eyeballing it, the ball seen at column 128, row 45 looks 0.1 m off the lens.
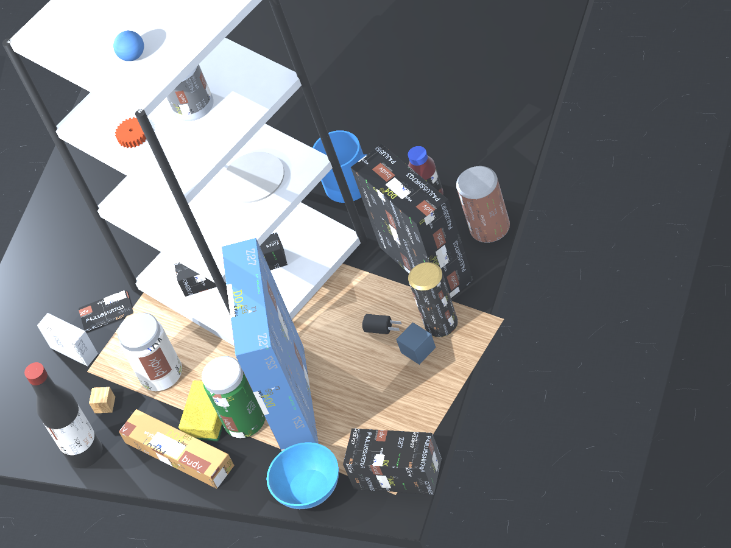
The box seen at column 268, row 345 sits 3.05 m from the camera.
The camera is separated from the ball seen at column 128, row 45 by 2.97 m.
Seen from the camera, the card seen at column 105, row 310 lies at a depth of 3.54 m.
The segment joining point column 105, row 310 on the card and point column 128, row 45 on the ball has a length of 0.69 m.
